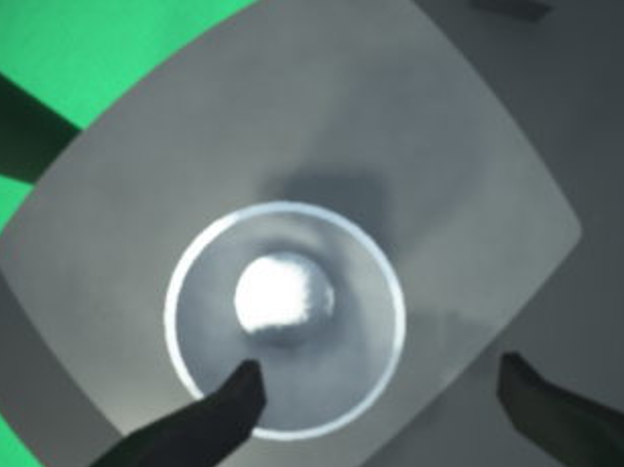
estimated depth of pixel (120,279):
7.8 in.
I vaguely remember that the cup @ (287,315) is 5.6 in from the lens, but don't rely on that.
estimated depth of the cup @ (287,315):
7.9 in.
